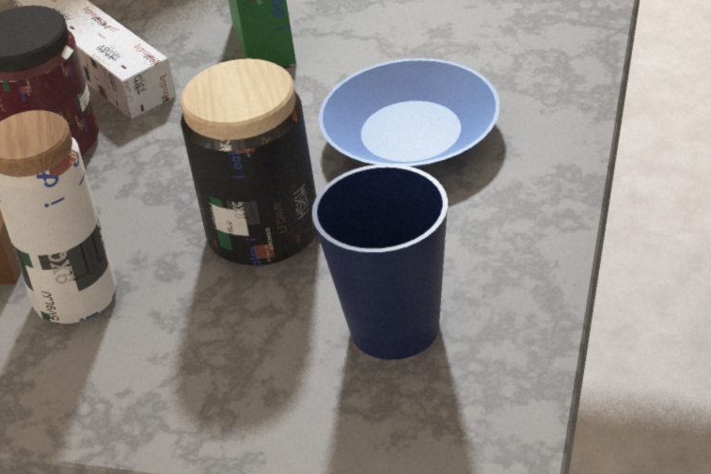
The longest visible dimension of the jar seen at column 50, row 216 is 15.5cm.
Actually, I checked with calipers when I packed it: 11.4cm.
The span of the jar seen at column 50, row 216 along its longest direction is 11.4cm.
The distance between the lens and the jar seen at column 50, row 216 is 70.8cm.
